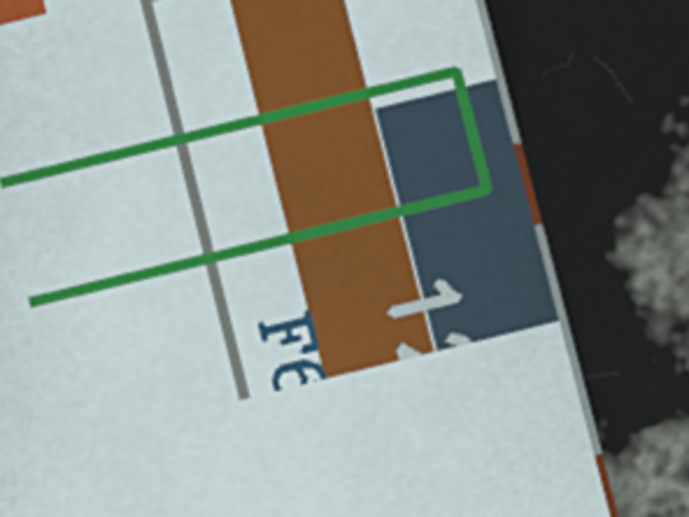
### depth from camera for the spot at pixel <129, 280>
17.1 centimetres

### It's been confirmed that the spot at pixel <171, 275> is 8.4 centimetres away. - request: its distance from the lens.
8.4 centimetres

